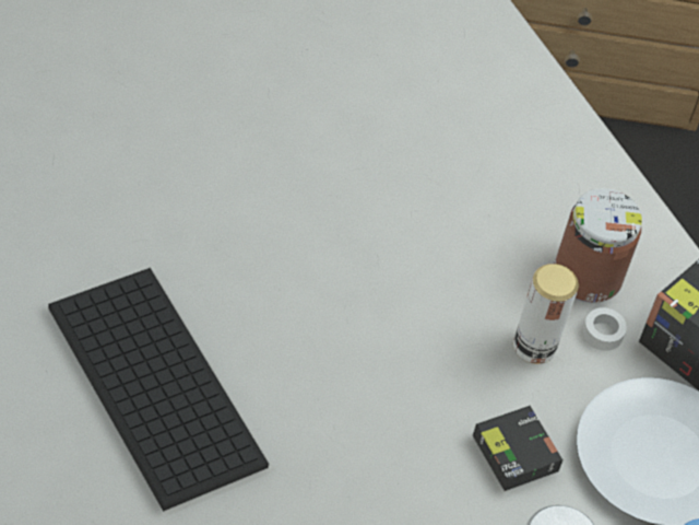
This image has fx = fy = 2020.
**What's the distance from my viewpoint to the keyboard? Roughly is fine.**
2.3 meters

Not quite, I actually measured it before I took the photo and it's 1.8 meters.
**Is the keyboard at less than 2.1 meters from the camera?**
yep

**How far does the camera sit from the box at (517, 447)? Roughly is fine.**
1.8 meters

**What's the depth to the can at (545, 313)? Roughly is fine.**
1.8 meters

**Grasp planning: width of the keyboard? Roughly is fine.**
0.1 meters

